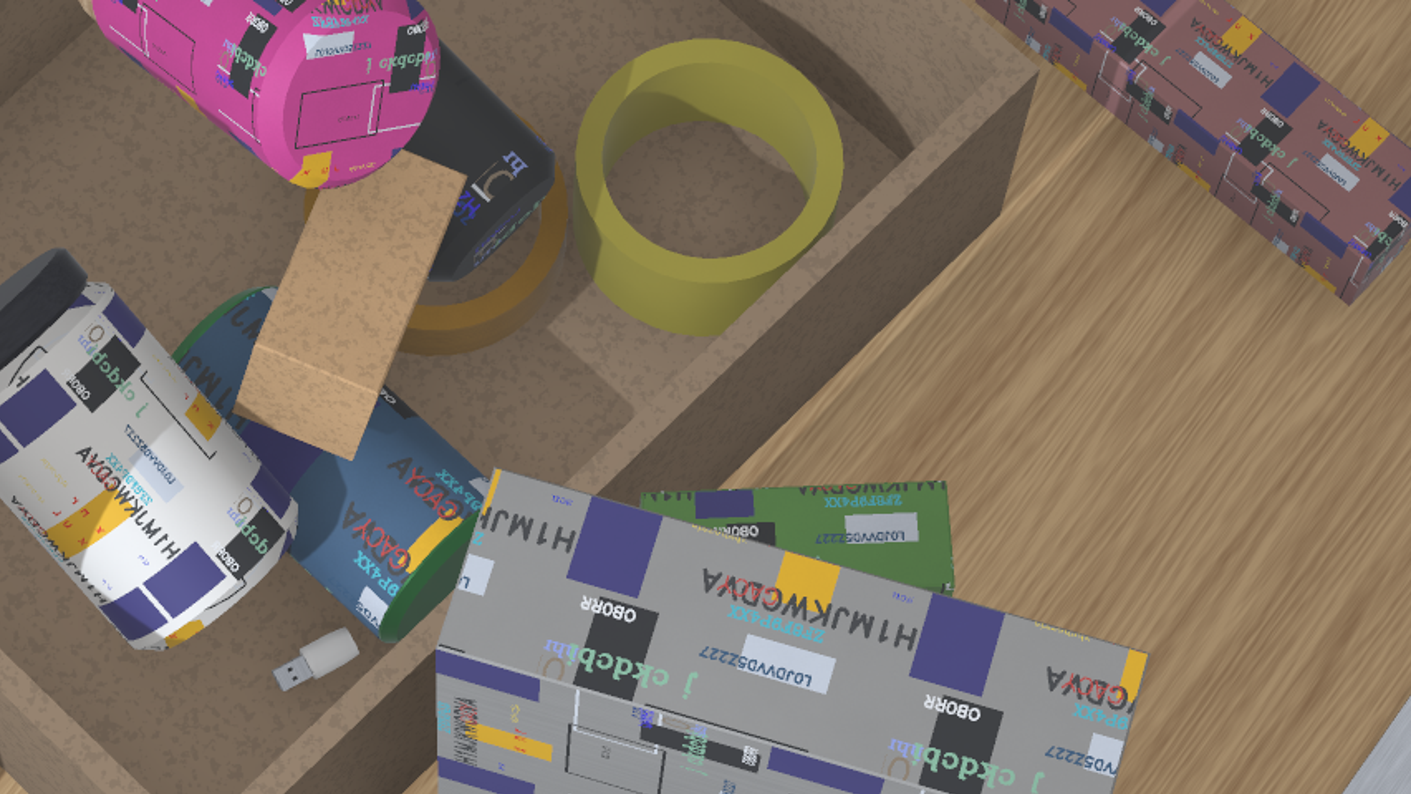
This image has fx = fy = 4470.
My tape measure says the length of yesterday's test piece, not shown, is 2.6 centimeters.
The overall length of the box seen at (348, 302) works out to 10 centimeters.
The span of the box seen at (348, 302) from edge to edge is 4 centimeters.
